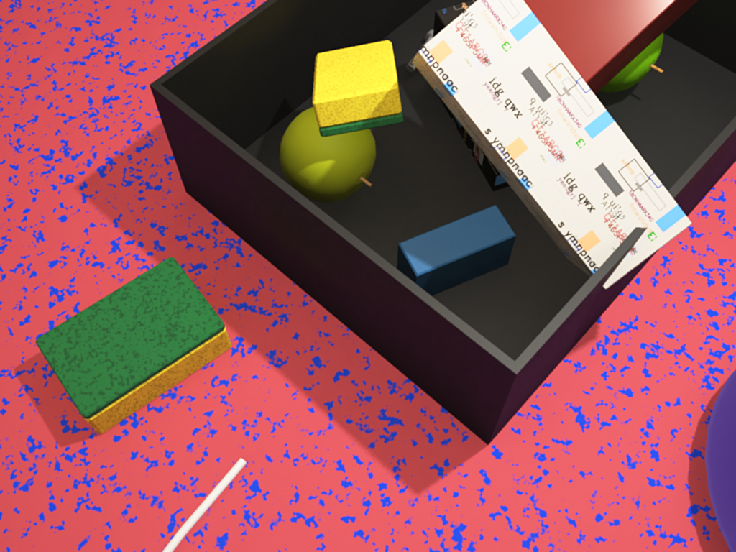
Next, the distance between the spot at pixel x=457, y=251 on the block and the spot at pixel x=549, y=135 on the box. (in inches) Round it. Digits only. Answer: 5
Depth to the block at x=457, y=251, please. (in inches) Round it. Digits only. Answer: 22
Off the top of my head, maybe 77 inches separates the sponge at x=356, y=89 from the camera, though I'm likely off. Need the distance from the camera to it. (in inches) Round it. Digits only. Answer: 21
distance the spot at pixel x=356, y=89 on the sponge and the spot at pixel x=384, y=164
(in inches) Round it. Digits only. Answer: 5
